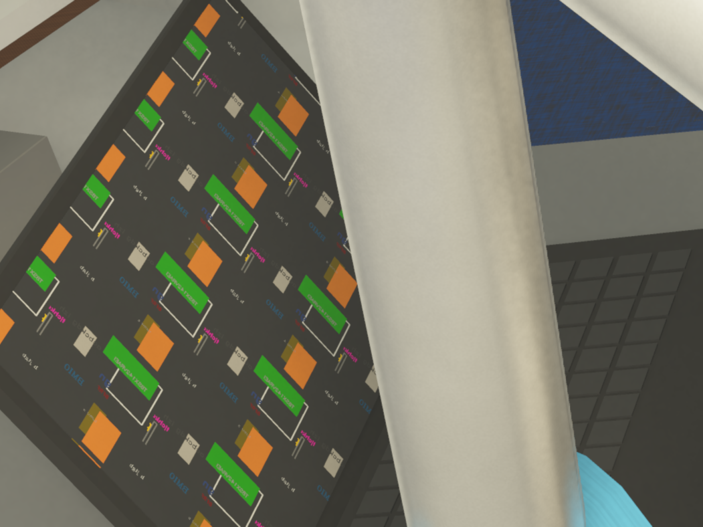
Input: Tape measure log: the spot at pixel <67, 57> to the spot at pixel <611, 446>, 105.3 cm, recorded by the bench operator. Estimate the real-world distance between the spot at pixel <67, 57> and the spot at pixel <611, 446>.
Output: 105.3 cm
